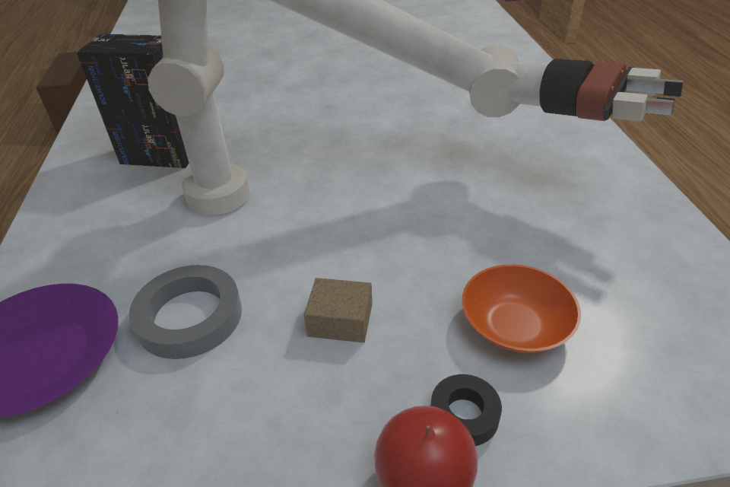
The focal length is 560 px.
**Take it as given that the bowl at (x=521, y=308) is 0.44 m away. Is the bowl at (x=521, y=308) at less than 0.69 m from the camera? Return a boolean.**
True

